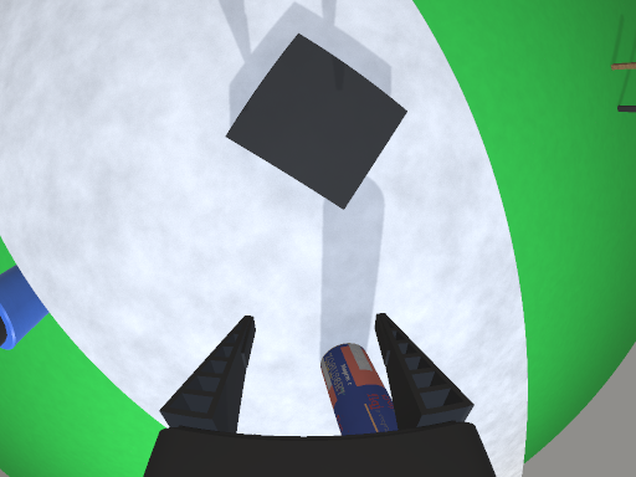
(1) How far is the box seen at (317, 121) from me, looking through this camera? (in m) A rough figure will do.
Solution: 0.2 m
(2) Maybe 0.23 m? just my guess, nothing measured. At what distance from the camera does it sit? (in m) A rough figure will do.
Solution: 0.2 m
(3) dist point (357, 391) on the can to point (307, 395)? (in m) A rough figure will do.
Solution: 0.11 m
